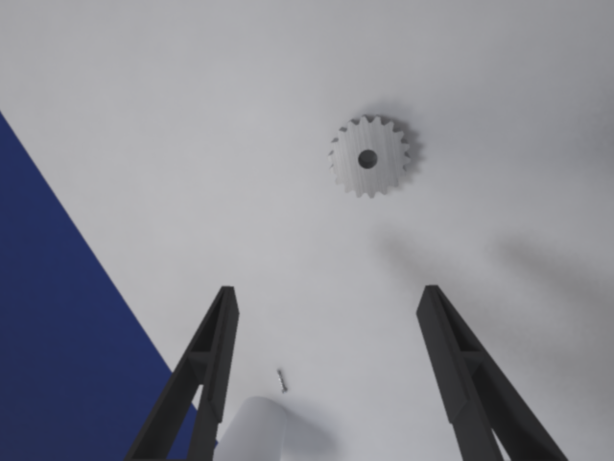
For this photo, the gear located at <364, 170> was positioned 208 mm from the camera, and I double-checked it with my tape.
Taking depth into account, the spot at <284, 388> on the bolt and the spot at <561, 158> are 276 mm apart.
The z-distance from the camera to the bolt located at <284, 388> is 314 mm.
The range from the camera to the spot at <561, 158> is 205 mm.
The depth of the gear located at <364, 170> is 208 mm.
